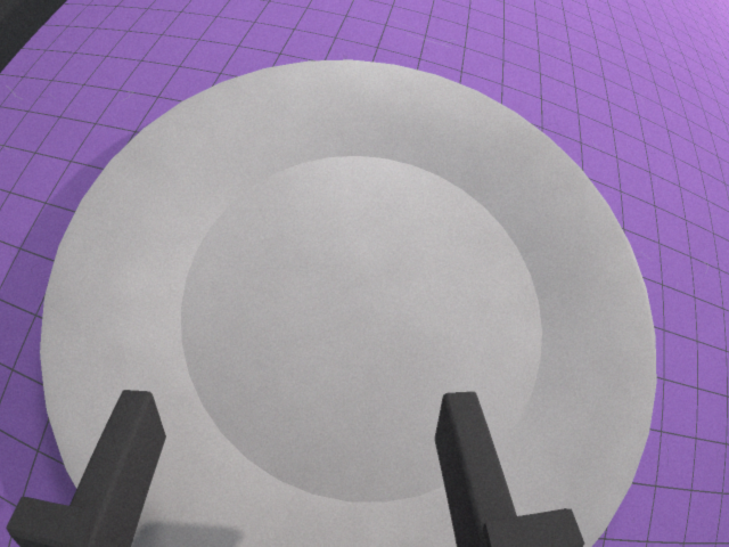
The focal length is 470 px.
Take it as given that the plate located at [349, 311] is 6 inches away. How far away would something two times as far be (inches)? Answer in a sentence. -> Going by the figure you gave, it's 12 inches.
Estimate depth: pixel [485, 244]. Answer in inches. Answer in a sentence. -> That's 6.7 inches.
